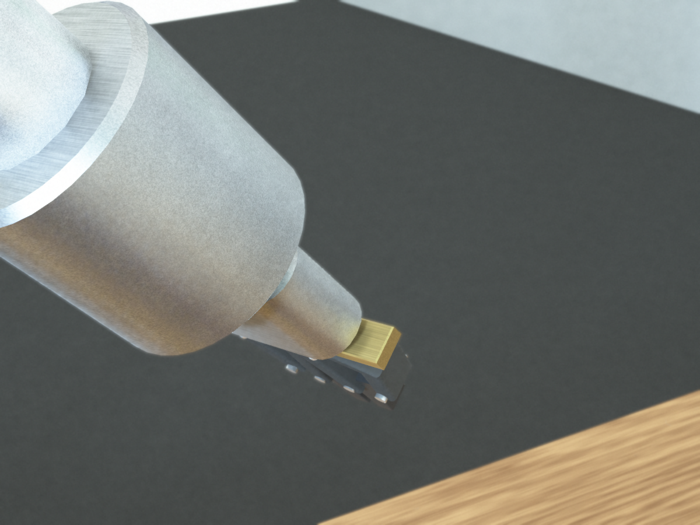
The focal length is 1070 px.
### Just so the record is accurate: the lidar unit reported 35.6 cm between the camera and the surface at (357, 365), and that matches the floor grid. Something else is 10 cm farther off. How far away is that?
That comes to 45.6 cm.

